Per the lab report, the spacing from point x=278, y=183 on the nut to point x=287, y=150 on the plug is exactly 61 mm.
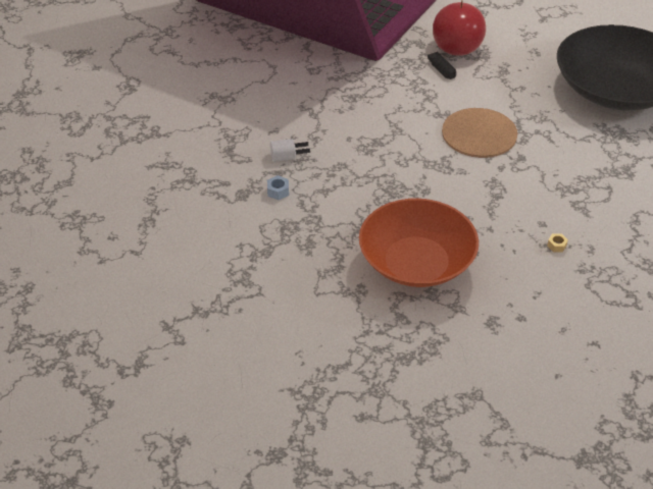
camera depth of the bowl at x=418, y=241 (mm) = 1399
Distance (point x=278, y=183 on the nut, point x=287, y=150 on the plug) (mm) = 61
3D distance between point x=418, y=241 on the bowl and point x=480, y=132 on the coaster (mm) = 263
